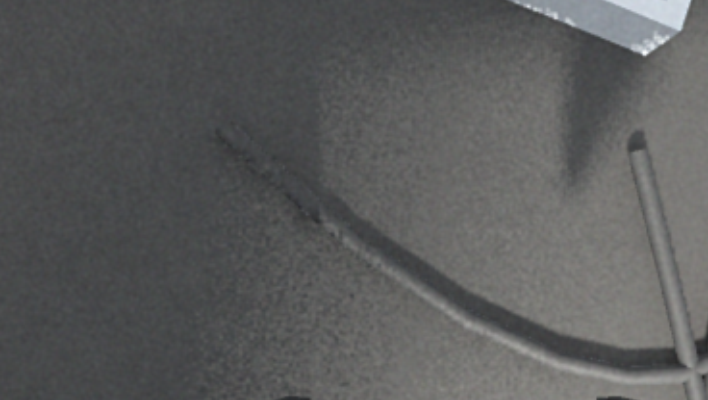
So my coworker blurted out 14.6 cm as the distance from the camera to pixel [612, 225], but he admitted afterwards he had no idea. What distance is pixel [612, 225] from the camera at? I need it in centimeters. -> about 20.5 cm
